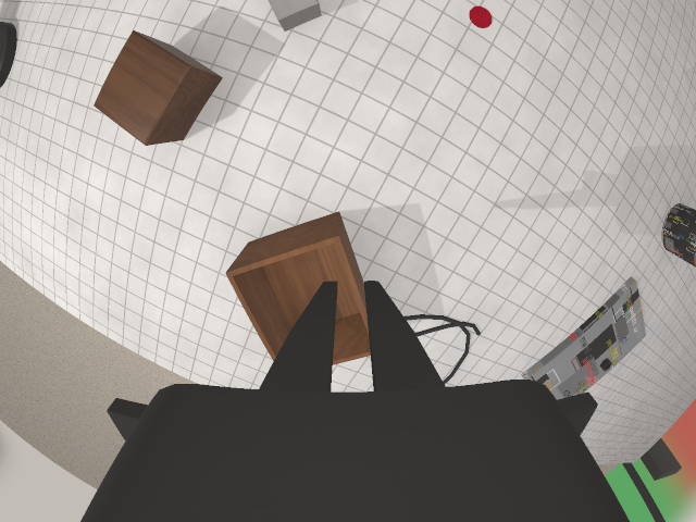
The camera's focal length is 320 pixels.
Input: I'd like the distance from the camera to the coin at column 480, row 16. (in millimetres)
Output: 187
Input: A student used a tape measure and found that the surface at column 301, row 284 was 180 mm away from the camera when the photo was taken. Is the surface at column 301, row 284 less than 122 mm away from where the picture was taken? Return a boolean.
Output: false
